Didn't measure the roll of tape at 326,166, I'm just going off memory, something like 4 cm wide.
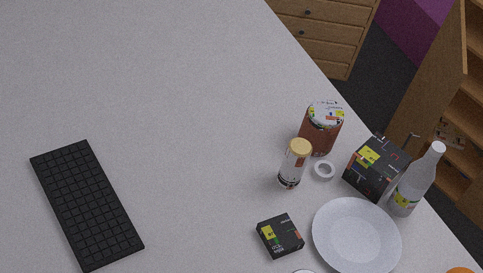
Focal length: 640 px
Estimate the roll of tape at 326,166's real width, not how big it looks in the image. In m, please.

0.05 meters.

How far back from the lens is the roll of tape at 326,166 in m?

1.51 meters.

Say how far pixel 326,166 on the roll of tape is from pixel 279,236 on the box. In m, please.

0.24 meters.

